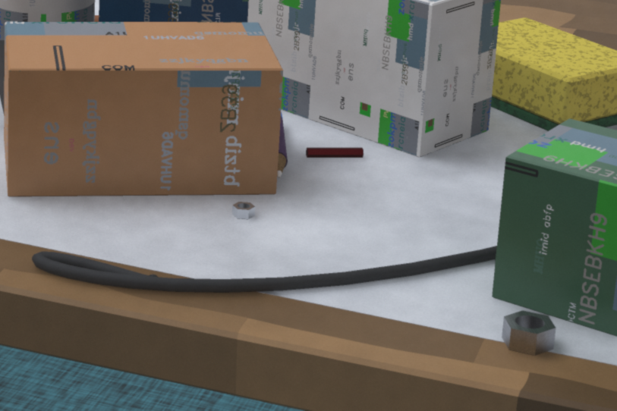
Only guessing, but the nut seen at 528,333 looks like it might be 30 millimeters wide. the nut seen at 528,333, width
Close to 21 millimeters.
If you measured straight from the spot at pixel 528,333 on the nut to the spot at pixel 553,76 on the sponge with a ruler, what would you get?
Looks like 279 millimeters.
